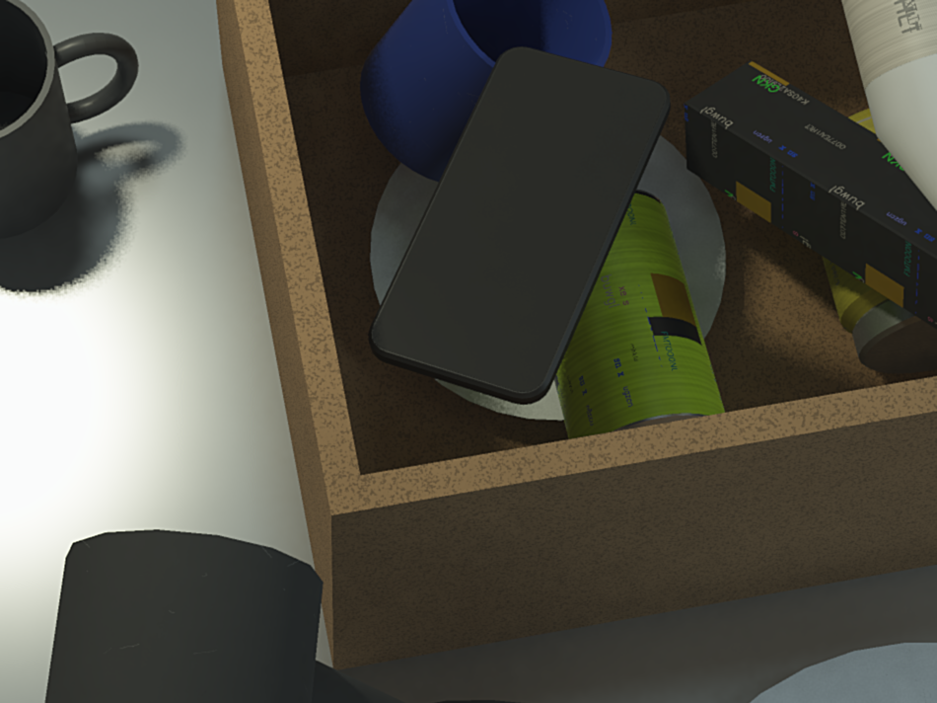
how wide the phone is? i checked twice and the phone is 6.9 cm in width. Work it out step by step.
Real size = 6.9 cm (from the question)
Answer: 6.9 cm
